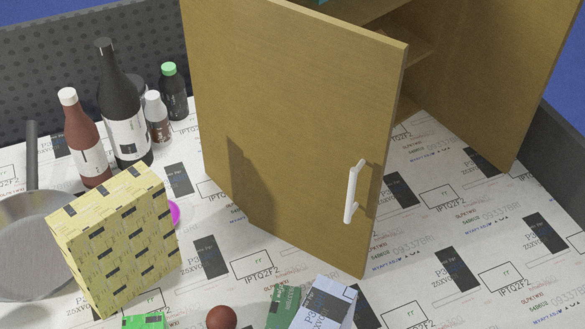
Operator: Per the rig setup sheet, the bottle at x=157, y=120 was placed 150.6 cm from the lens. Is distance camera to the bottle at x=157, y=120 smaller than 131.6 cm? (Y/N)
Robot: N.
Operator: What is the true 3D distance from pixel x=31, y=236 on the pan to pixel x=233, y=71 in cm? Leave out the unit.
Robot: 66.3
